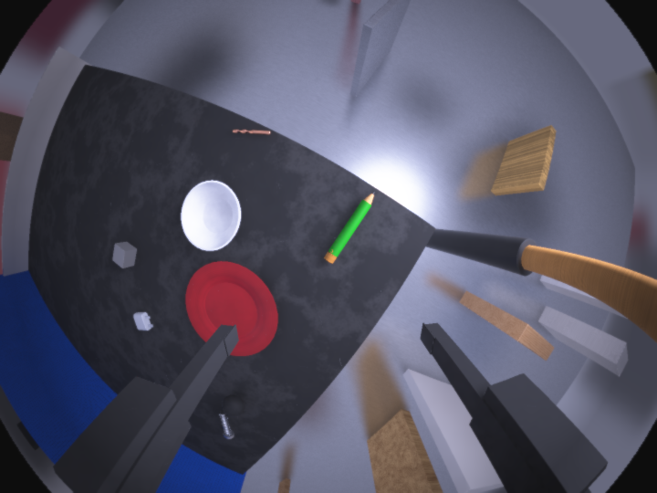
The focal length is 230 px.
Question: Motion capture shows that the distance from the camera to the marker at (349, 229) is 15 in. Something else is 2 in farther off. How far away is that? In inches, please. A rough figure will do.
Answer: 17

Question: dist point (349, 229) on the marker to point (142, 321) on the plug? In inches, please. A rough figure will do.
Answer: 20

